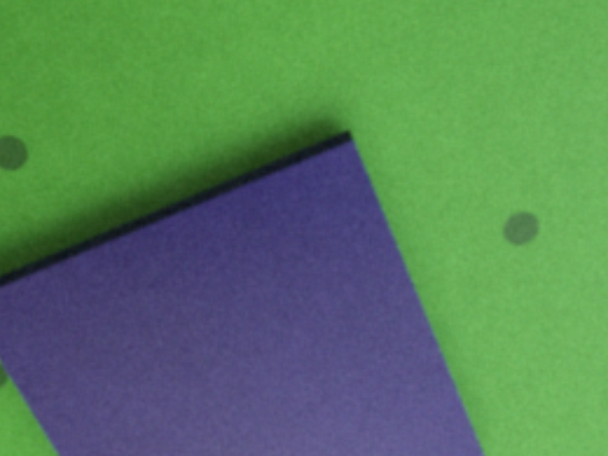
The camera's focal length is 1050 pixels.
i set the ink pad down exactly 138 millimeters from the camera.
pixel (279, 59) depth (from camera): 144 millimeters
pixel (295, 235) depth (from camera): 150 millimeters
